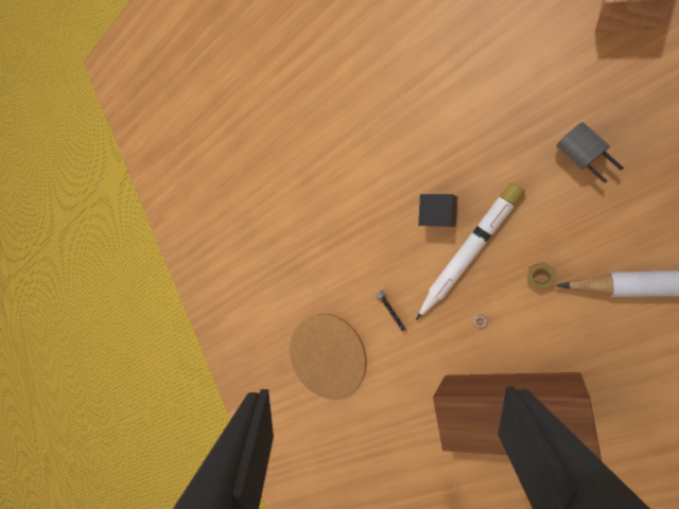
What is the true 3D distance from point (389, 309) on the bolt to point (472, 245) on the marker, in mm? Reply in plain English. Straight-line distance, point (389, 309) on the bolt to point (472, 245) on the marker: 97 mm.
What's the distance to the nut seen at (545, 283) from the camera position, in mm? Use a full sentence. In camera coordinates, the nut seen at (545, 283) has a depth of 301 mm.
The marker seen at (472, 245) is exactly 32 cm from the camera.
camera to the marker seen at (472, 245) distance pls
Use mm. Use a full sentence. The marker seen at (472, 245) is at a depth of 320 mm.
